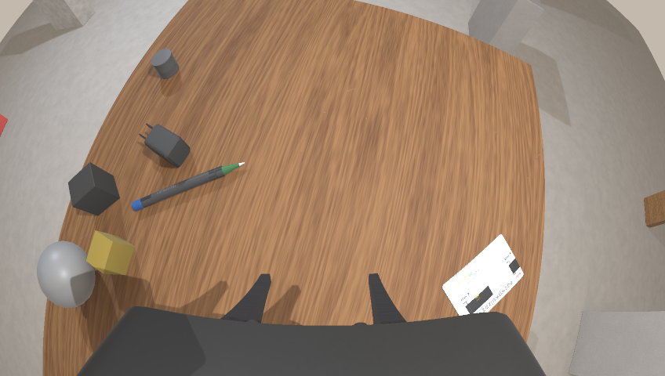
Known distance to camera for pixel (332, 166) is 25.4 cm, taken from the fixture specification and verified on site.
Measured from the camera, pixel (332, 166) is 25.4 cm away.
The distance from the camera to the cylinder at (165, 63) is 25.5 cm.
